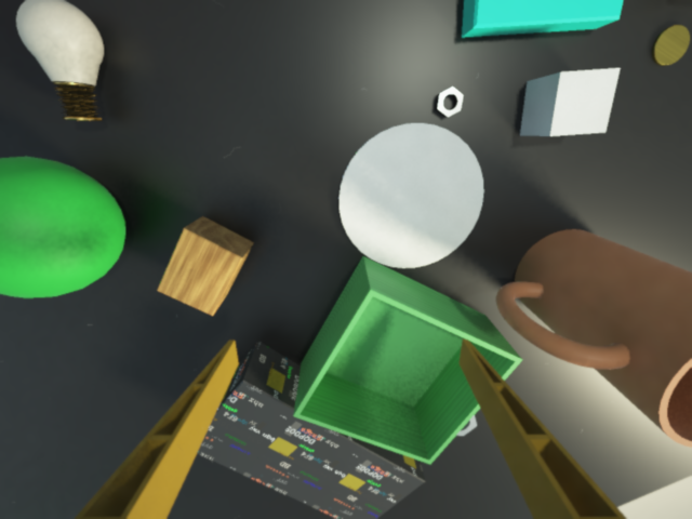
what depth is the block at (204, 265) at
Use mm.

183 mm

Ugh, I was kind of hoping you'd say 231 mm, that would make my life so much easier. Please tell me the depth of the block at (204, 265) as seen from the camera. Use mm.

183 mm

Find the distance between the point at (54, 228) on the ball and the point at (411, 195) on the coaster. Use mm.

182 mm

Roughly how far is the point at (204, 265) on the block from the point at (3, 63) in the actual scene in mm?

147 mm

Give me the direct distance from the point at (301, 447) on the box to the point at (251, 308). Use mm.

103 mm

